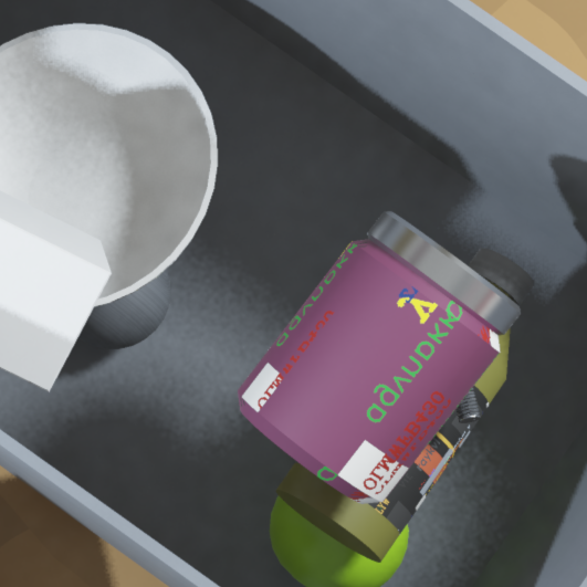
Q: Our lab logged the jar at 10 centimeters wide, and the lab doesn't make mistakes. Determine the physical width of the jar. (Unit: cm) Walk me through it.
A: Real size ≈ 10.0 cm, as given
There's nothing to calculate: the width is 10.0 cm.
